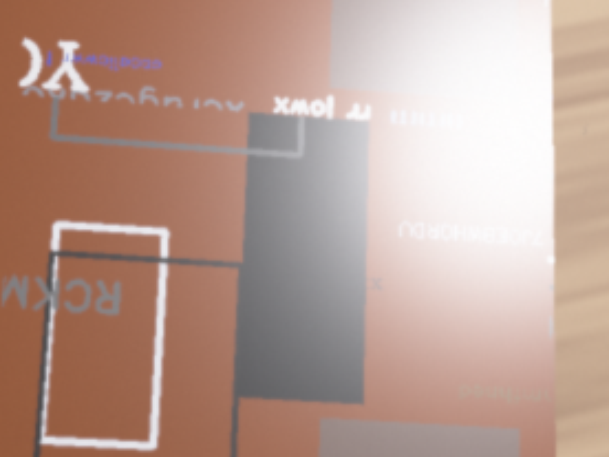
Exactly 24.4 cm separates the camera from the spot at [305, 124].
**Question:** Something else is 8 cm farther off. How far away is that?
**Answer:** 32.4 cm

